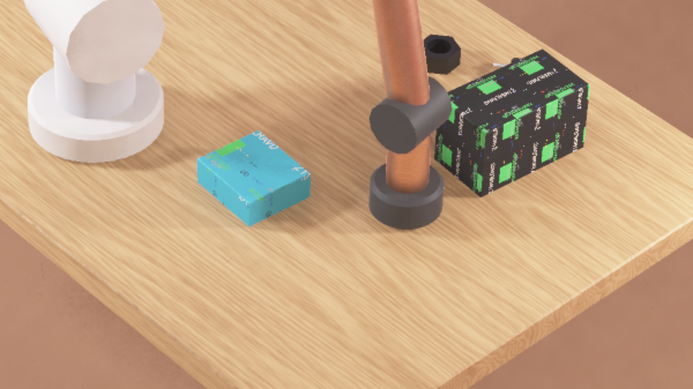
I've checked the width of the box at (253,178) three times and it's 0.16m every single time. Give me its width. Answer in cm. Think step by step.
True size ≈ 16.0 cm (given)
Answer: 16.0 cm
